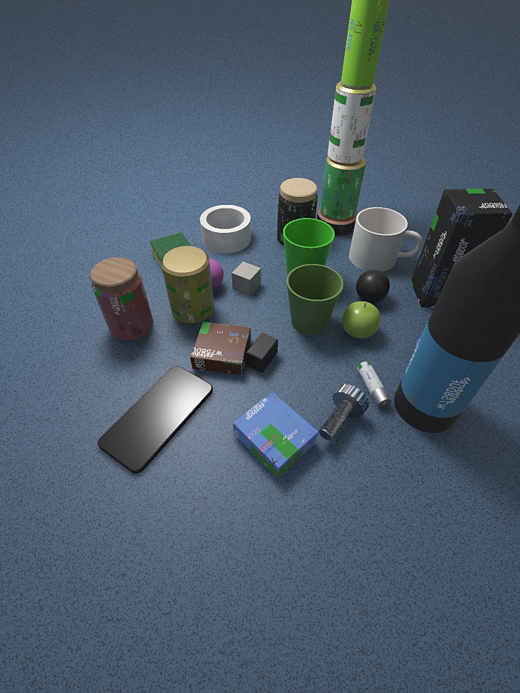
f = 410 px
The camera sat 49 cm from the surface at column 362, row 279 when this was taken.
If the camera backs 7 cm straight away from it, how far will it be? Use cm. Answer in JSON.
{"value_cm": 56}
